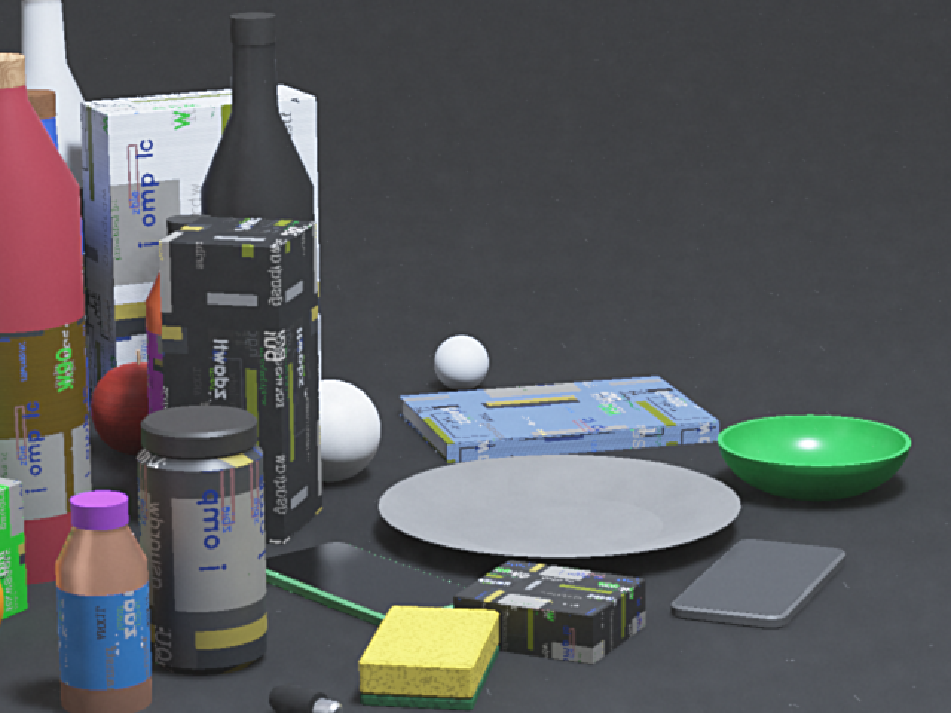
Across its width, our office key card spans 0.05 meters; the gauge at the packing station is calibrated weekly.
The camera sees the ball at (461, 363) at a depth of 2.4 meters.
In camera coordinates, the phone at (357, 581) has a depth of 1.95 meters.
